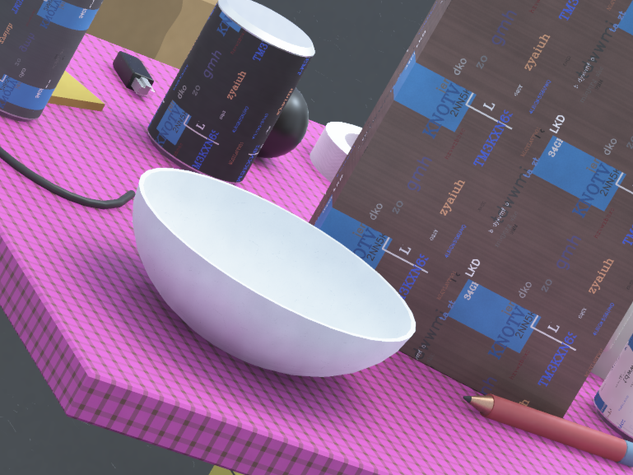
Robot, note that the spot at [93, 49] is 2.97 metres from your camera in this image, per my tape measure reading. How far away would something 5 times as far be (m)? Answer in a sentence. It works out to 14.85 metres.
